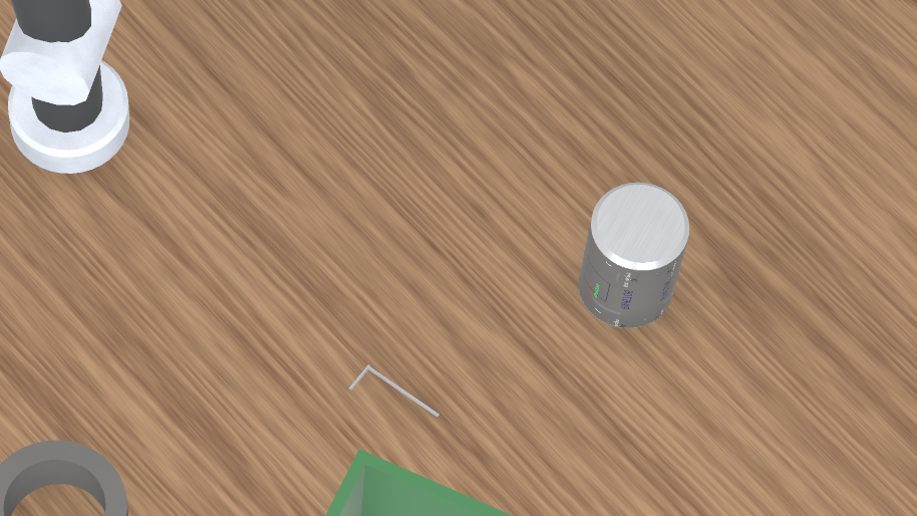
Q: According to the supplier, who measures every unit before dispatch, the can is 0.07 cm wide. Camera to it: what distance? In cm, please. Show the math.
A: 0.07 cm can't be right, so I'll go by the picture.
Actual size ~ 7.2 cm
Endpoints: (586, 243), (679, 266)
Size in the image = sqrt((679 - 586)**2 + (266 - 243)**2) = 96 px
Focal length ~ 3170 px
Distance = focal length * actual size / size in the image = 3170 * 7.2 / 96 = 237.8 cm
